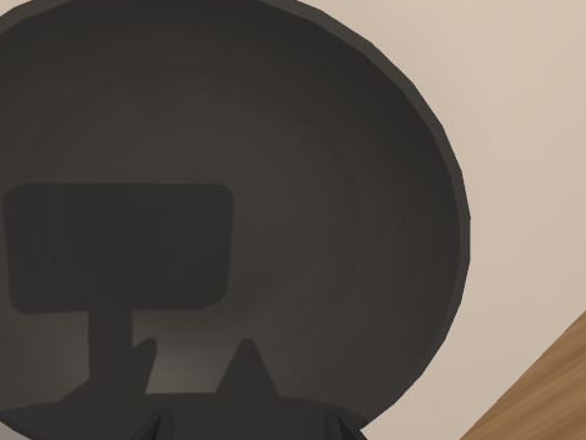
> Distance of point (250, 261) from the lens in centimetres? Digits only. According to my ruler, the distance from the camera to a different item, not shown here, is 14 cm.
19
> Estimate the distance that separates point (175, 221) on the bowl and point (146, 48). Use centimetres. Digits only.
6
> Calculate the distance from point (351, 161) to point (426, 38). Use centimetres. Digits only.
4.3
